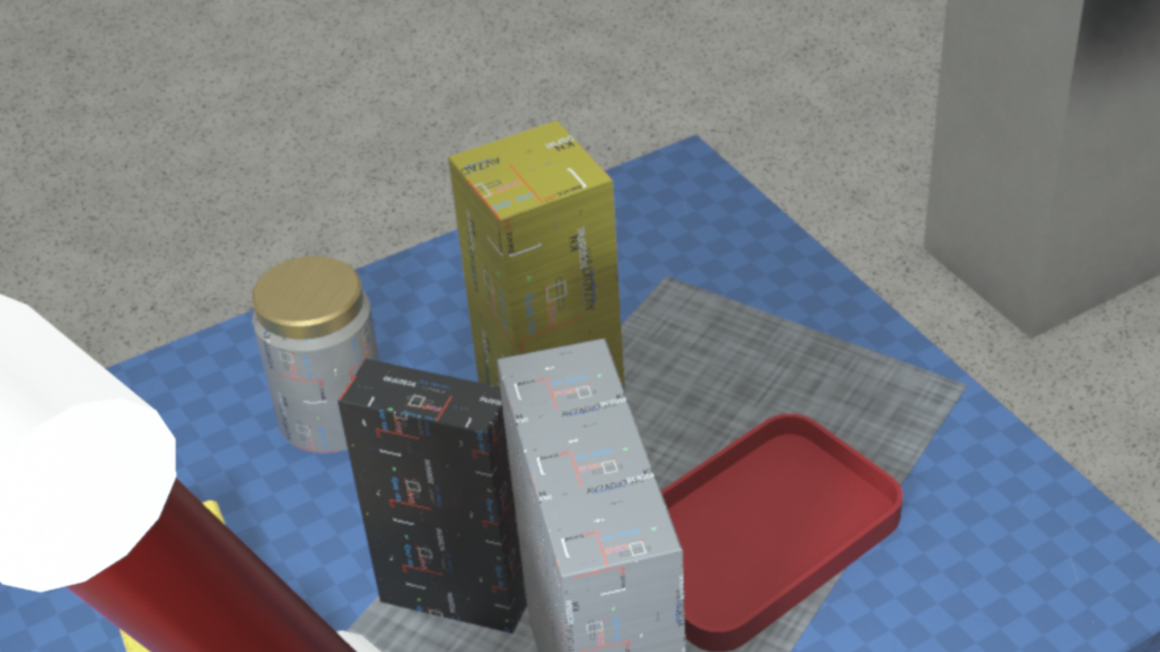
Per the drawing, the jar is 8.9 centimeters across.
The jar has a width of 8.9 centimeters.
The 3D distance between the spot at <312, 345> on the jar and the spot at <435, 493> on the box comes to 21.3 centimeters.
